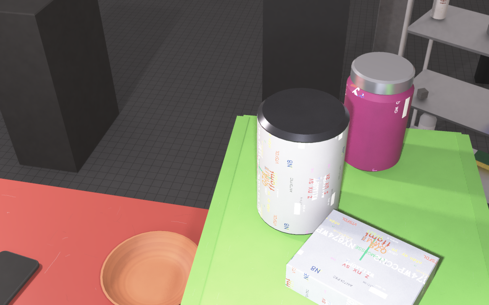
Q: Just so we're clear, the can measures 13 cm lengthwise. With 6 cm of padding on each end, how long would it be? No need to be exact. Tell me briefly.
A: It works out to 25 cm.
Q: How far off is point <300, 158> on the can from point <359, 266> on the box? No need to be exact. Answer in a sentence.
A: In the real scene, point <359, 266> on the box and point <300, 158> on the can are separated by 10 cm, point to point.
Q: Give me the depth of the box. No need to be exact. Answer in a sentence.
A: The range from the camera to the box is 43 cm.
